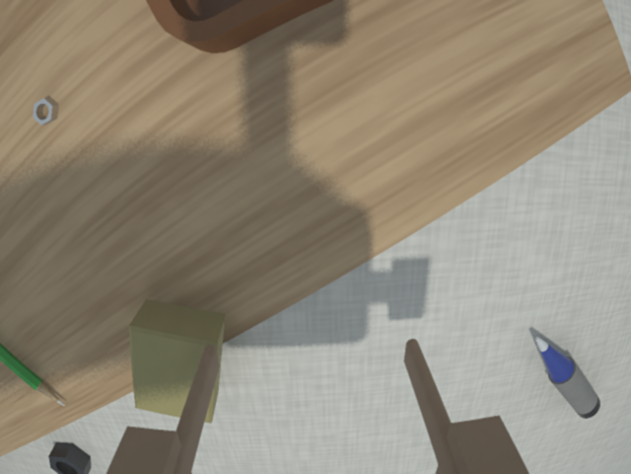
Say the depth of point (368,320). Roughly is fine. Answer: roughly 0.17 meters
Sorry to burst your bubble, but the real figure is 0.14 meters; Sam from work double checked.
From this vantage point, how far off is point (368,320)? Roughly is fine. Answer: 0.14 meters
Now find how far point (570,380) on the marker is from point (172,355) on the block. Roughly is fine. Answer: roughly 0.16 meters
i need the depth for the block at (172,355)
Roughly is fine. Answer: roughly 0.12 meters
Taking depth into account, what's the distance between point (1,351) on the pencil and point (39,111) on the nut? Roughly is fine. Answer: roughly 0.11 meters
